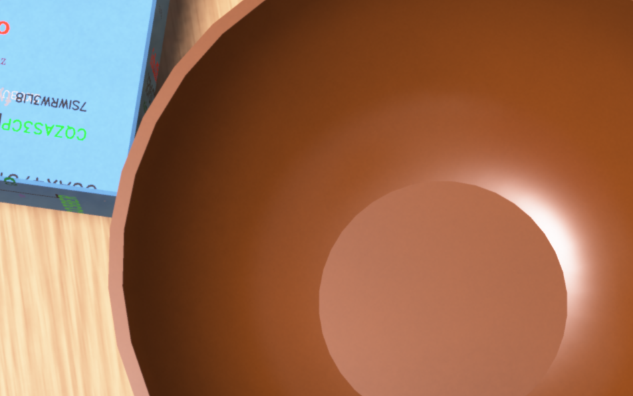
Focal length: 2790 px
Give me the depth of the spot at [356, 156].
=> Roughly 0.64 meters.
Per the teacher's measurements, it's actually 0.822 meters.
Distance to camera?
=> 0.822 meters from the camera.
